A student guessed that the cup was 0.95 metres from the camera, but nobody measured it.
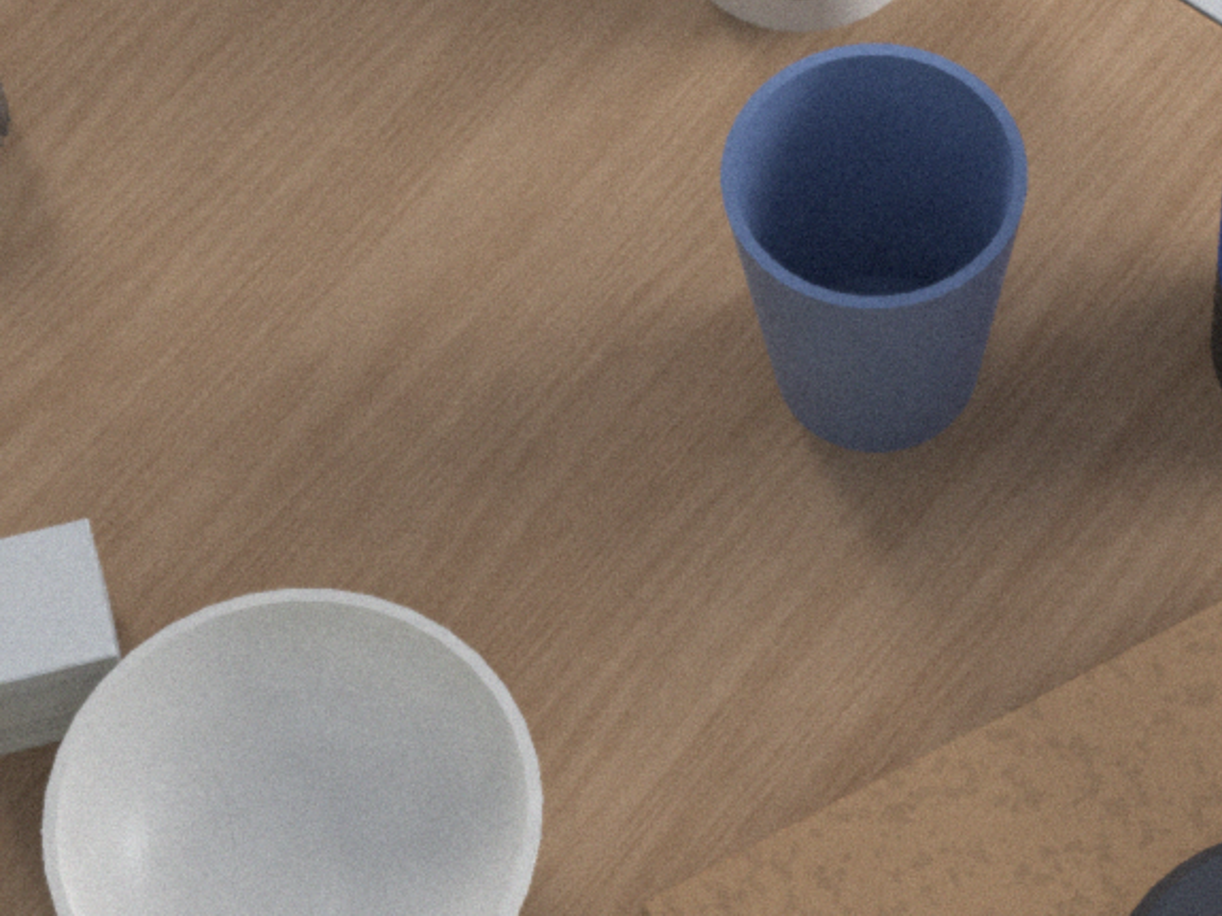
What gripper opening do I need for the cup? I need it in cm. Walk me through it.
Distance: about 121.7 cm
Opposite edges: (749, 284), (1022, 202)
Span in the image = sqrt((1022 - 749)^2 + (284 - 202)^2) = 285 px
Focal length: about 5540 px
True span = distance * span in the image / focal length = 121.7 * 285 / 5540 = 6.3 cm
